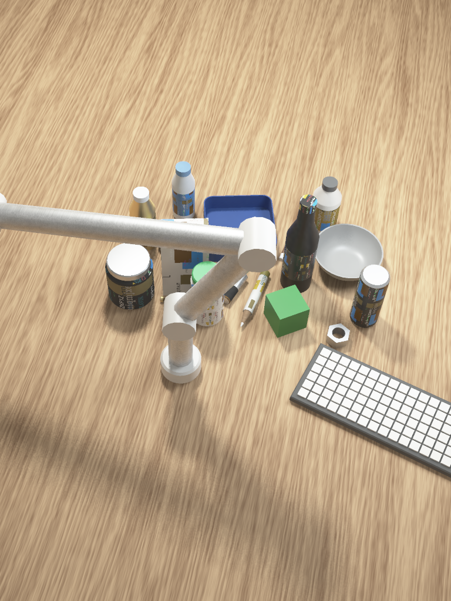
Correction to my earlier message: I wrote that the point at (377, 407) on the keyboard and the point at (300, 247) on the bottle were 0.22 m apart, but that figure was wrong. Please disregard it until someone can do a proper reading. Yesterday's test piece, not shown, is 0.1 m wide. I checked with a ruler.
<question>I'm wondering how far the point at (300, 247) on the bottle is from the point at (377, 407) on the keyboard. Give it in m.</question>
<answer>0.31 m.</answer>
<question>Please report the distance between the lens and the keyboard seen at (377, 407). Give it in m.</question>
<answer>1.45 m.</answer>
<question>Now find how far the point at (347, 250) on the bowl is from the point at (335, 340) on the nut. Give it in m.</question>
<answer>0.23 m.</answer>
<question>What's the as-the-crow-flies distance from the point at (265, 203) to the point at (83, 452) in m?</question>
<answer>0.64 m.</answer>
